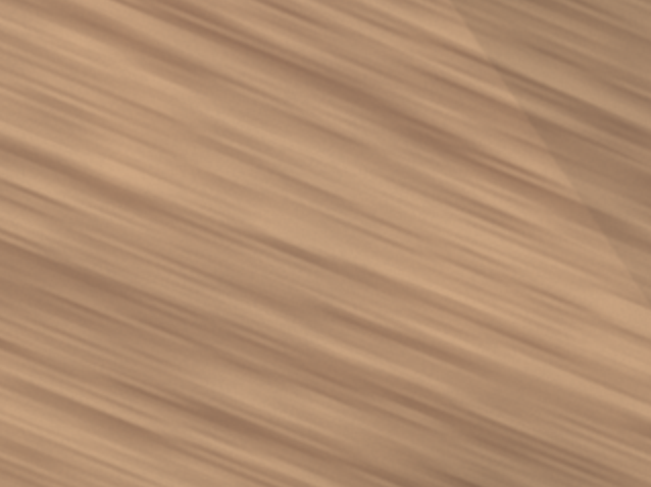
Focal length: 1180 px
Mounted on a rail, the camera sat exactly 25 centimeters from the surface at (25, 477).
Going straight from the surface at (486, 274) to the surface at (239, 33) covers 6.9 centimeters.
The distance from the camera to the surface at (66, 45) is 24.3 centimeters.
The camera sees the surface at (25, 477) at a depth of 25 centimeters.
